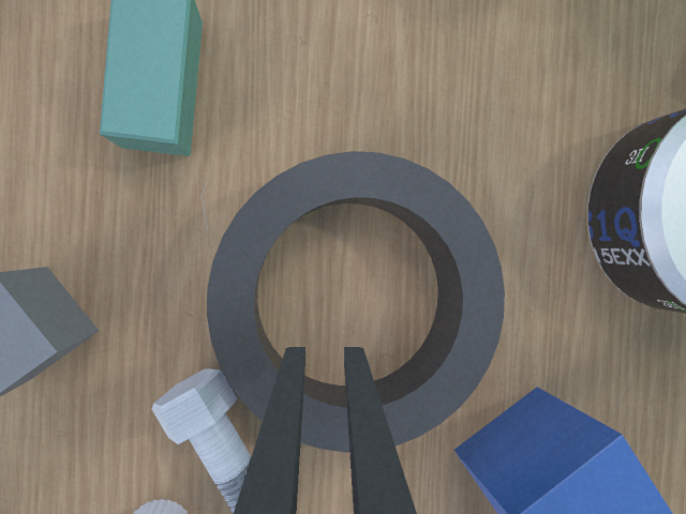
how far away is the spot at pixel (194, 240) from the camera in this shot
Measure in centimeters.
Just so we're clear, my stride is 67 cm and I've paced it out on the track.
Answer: 16.2
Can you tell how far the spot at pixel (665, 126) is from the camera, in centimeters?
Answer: 16.3
